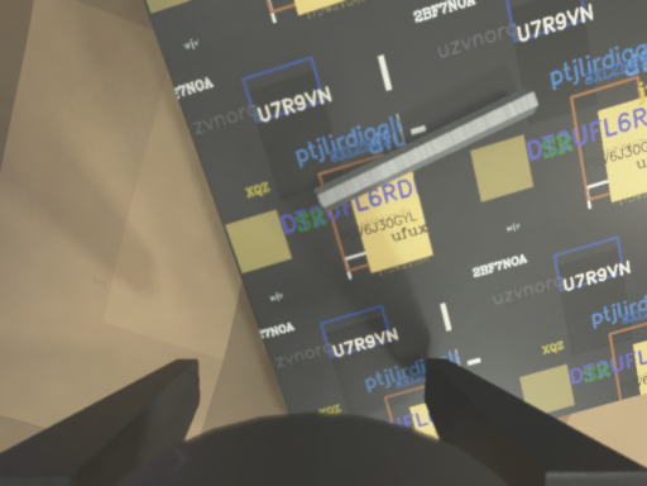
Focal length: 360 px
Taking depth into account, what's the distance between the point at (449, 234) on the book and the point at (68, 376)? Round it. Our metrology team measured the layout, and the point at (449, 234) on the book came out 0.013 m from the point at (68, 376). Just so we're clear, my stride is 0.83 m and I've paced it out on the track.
Roughly 0.17 m. The 0.013 m figure must have the wrong number or unit.

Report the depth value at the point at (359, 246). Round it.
About 0.13 m

